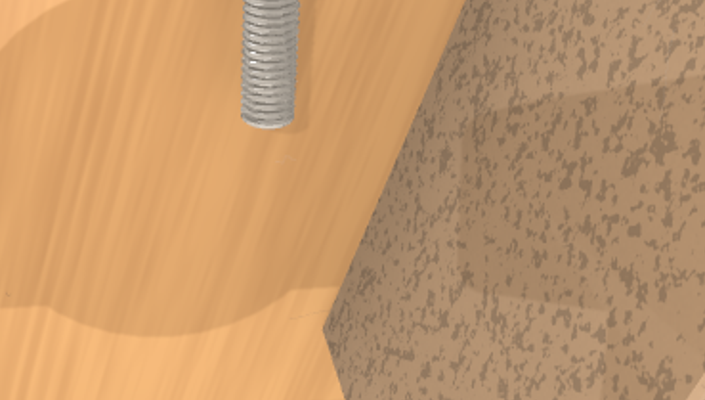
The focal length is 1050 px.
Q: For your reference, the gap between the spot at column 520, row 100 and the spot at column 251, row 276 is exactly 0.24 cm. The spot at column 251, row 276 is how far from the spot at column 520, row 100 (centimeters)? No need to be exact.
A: It looks closer to 7 cm, so I'd double-check that 0.24 cm.
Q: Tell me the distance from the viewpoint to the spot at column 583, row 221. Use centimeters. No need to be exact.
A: That's 15 cm.
